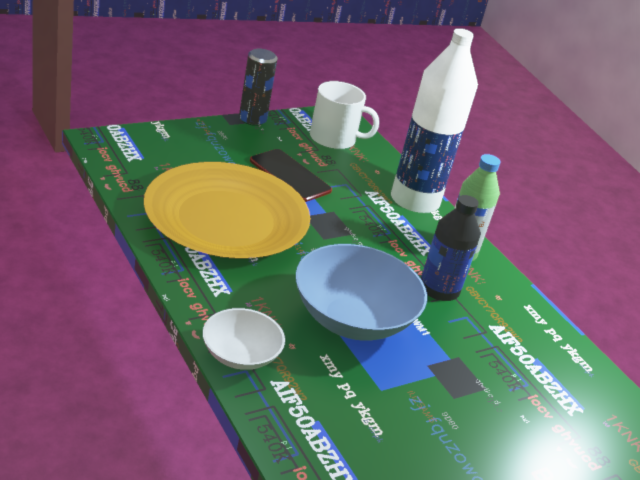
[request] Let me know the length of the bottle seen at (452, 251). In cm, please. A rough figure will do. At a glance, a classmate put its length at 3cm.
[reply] roughly 17cm
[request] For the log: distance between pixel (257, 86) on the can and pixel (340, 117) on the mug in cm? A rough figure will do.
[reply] roughly 16cm
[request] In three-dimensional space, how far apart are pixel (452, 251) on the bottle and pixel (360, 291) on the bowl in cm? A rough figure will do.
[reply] roughly 15cm
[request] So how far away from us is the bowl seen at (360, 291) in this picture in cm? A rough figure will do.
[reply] roughly 137cm
